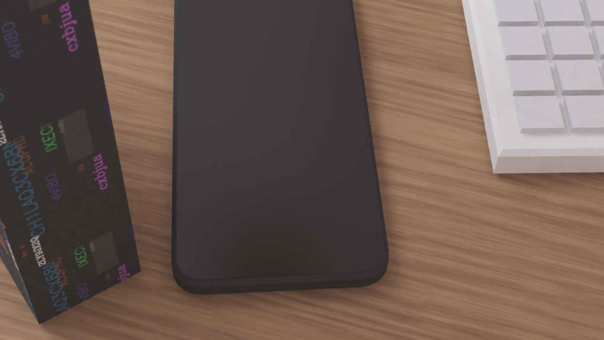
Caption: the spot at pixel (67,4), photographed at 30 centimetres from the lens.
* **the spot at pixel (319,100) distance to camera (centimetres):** 46.9
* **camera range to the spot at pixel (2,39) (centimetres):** 29.5
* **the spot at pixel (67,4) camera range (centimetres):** 30
